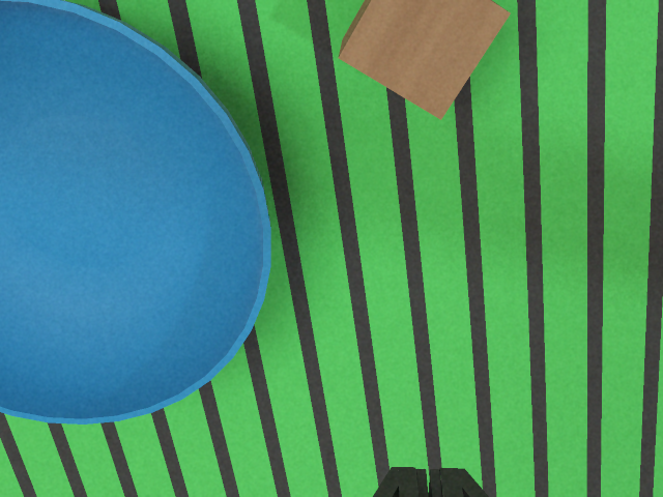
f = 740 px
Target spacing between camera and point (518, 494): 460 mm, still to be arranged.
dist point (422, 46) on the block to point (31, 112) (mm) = 169
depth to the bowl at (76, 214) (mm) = 334
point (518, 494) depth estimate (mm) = 394
